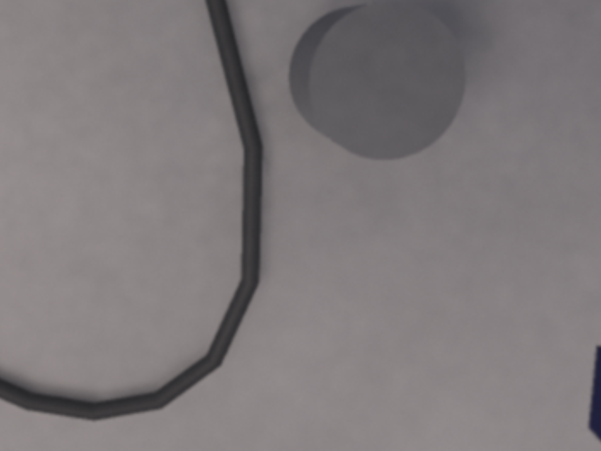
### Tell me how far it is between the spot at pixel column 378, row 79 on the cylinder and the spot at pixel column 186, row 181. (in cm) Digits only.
6.1

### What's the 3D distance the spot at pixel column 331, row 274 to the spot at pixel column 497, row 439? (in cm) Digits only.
7

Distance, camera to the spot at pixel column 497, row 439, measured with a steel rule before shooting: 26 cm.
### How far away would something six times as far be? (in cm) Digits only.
156

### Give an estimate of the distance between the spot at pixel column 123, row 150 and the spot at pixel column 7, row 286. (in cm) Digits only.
4.8

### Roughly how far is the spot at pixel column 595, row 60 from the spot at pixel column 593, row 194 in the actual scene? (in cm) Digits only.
3.6

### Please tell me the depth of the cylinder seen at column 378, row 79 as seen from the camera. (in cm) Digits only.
19.9

